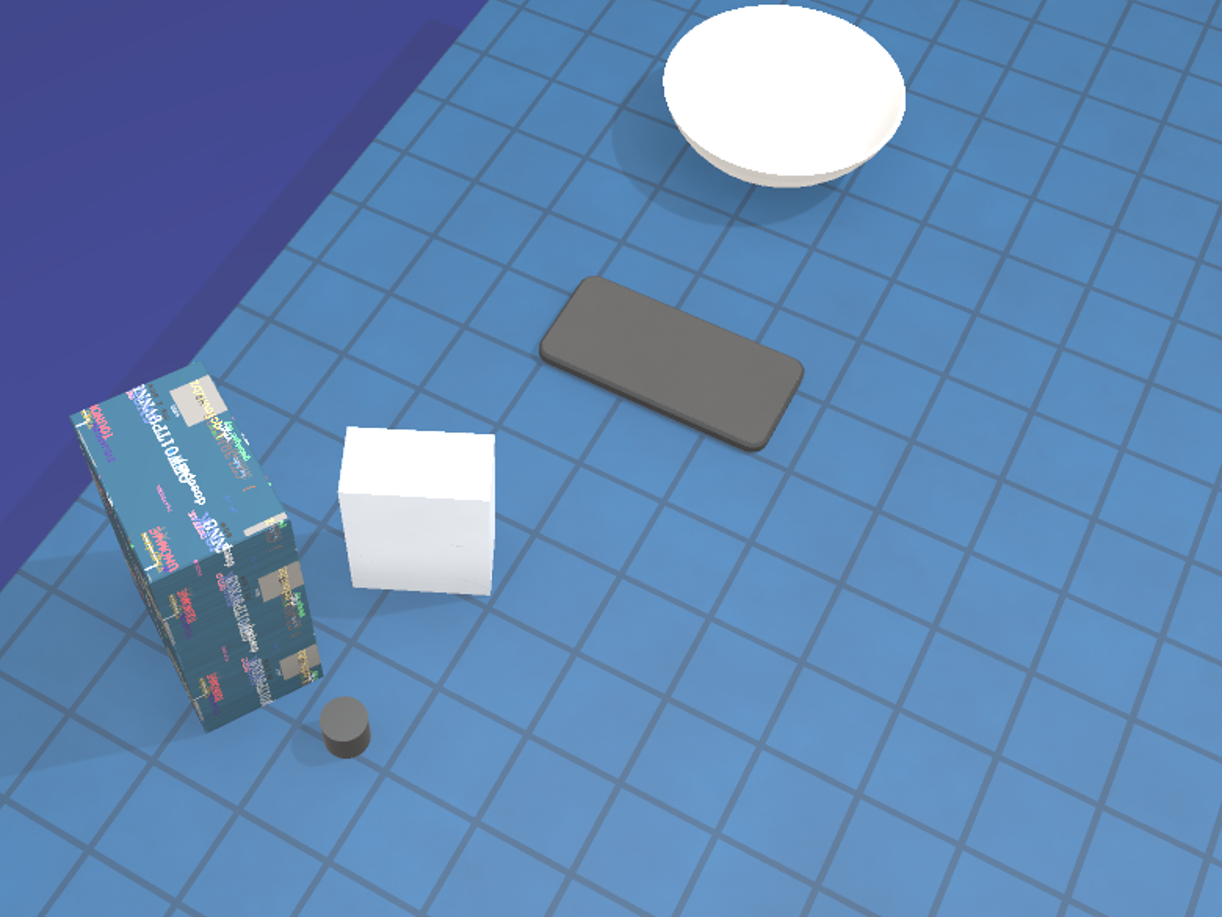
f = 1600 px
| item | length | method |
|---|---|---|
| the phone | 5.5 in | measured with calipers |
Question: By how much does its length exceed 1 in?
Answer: That would be 4.5 in.

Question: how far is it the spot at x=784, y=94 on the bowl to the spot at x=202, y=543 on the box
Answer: Straight line: 21.3 in.

